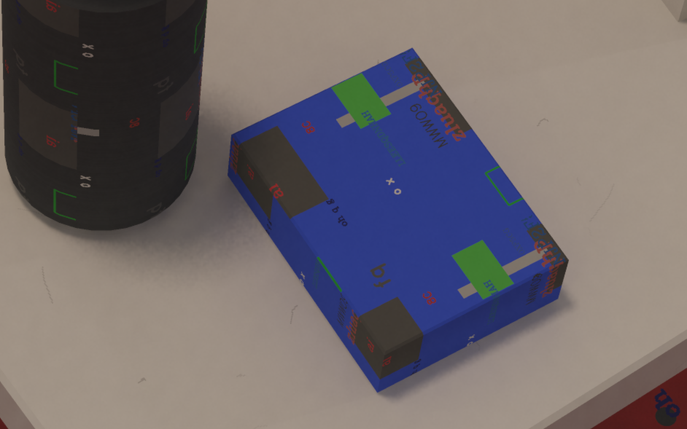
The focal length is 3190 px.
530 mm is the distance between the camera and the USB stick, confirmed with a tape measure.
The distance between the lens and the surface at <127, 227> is 1020 mm.
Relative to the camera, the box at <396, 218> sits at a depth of 1006 mm.
